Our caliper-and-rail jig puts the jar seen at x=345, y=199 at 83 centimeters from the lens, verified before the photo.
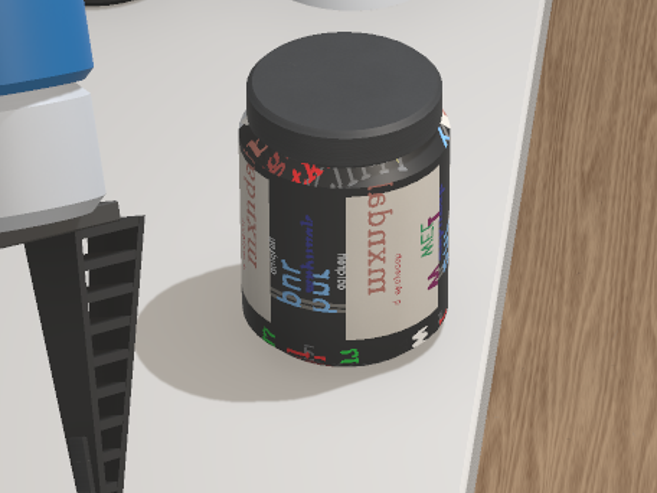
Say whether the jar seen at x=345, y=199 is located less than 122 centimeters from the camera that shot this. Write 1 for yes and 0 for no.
1
